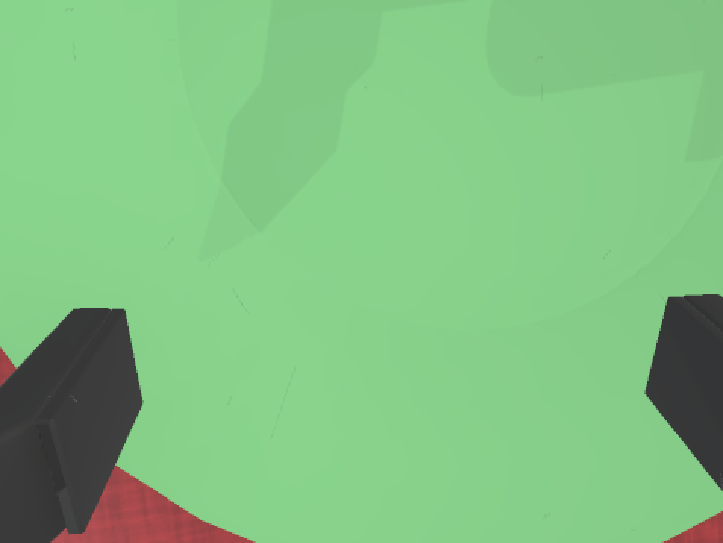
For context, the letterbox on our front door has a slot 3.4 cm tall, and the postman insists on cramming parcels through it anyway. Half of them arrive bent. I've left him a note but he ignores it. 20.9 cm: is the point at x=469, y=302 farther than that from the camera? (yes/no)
no
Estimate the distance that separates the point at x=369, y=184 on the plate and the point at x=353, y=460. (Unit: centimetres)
6.4 cm
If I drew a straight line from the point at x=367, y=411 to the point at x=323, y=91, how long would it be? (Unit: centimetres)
7.6 cm
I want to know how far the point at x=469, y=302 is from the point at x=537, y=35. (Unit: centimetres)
6.8 cm
